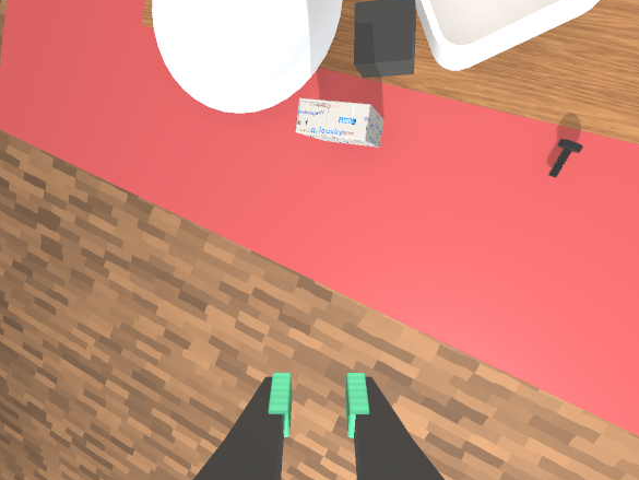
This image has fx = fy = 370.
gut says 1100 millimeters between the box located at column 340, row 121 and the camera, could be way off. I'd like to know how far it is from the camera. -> about 307 millimeters
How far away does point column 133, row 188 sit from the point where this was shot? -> about 494 millimeters
